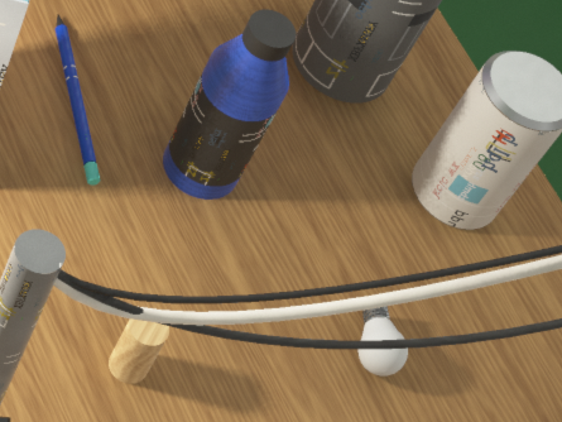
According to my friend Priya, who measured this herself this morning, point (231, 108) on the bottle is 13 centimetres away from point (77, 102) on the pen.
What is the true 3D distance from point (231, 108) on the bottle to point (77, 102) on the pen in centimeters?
13 centimetres
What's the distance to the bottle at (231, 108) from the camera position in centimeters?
~102.4 centimetres
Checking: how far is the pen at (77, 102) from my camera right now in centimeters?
~109.7 centimetres
